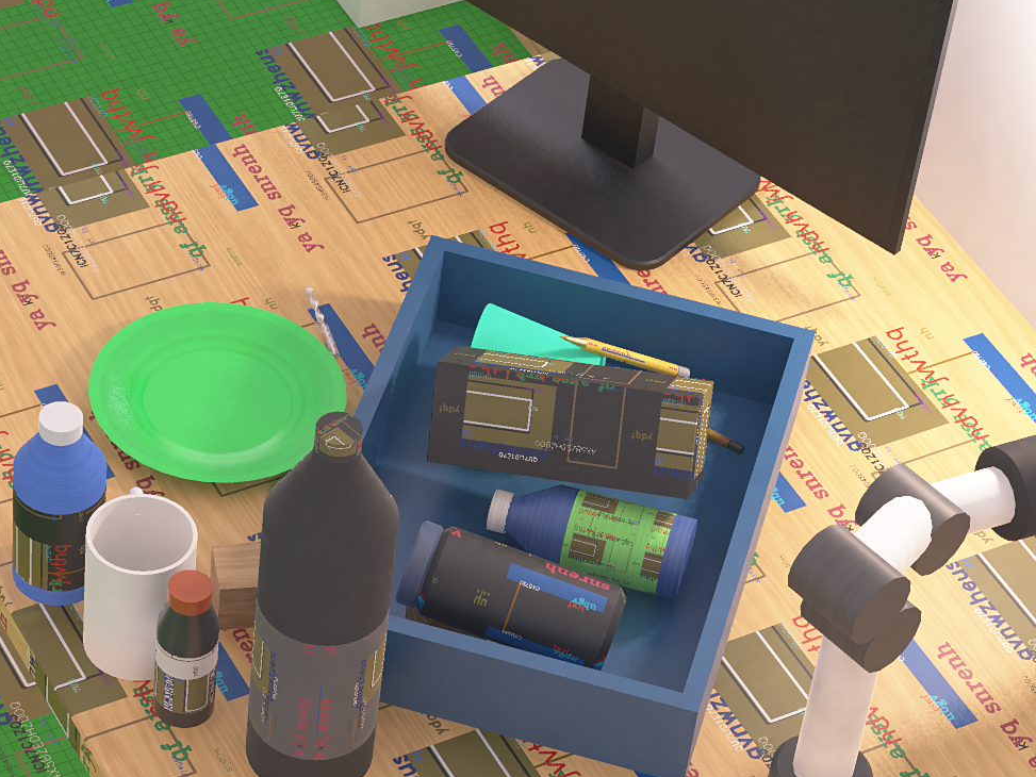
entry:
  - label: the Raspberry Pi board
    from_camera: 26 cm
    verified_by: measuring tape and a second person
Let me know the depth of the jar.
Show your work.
Actual size ≈ 14.9 cm
Edge pixels: (409, 560), (613, 634)
Size in the image = √((613 - 409)² + (634 - 560)²) = 217 px
Focal length ≈ 3730 px
Depth = focal length · actual size / size in the image = 3730 · 14.9 / 217 = 256.1 cm
